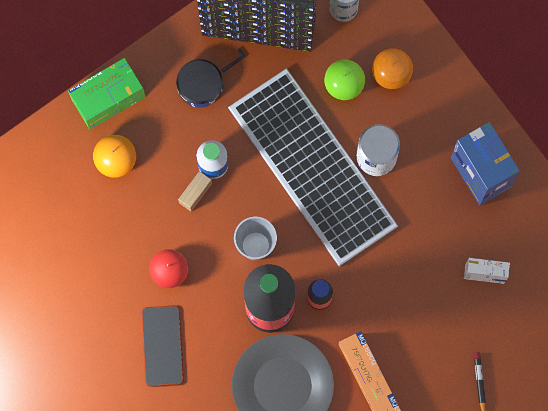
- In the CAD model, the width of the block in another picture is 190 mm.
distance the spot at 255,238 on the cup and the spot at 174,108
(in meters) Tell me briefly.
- ~0.29 metres
